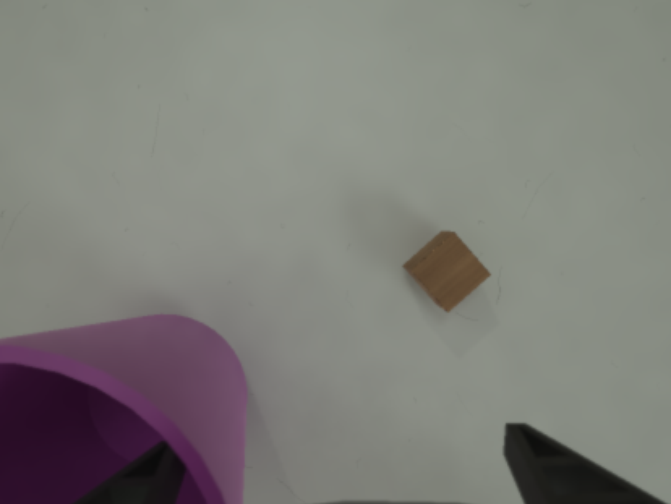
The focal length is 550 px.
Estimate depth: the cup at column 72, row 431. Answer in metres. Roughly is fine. 0.18 metres
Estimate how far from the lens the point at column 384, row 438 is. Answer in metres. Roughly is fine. 0.2 metres
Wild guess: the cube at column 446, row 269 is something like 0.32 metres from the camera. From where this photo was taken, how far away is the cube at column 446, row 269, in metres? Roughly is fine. 0.18 metres
